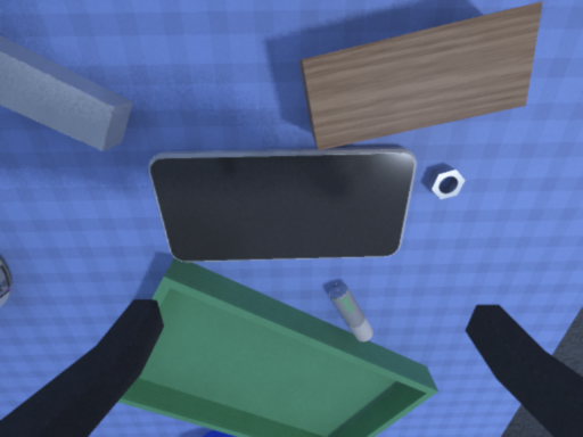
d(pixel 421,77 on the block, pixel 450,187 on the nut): 3 in.
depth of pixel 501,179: 7 in.
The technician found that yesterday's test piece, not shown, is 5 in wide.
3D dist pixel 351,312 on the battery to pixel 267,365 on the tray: 4 in.
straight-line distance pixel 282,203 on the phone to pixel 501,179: 5 in.
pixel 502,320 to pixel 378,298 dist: 5 in.
